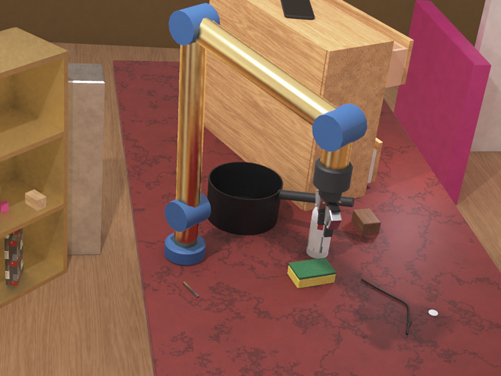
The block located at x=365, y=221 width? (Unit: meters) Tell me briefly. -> 0.06 meters wide.
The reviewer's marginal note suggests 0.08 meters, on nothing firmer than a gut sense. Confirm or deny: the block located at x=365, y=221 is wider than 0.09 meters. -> no
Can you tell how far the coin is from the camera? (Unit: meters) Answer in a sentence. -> I'd say 1.96 meters.
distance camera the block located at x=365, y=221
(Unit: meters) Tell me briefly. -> Looks like 2.19 meters.
